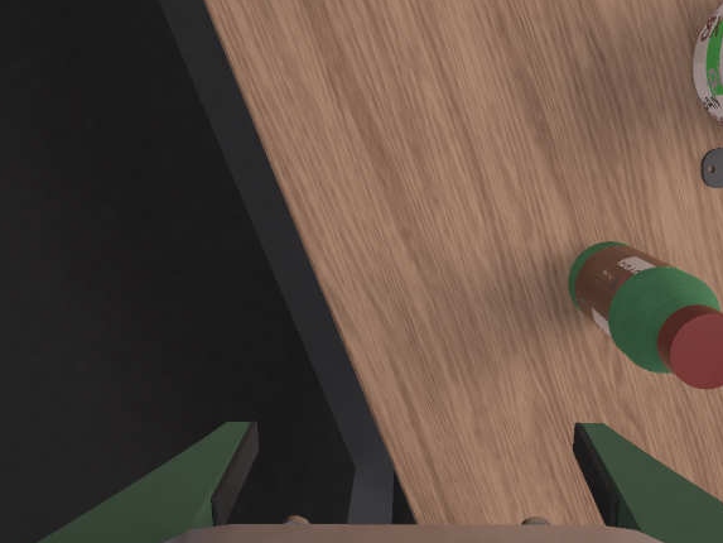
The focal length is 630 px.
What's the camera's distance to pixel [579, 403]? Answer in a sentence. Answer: The camera is 36 cm from pixel [579, 403].
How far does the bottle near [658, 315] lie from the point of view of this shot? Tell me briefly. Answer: 24 cm.
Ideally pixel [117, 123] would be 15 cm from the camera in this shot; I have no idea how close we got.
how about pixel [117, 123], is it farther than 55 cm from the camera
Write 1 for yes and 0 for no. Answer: 1
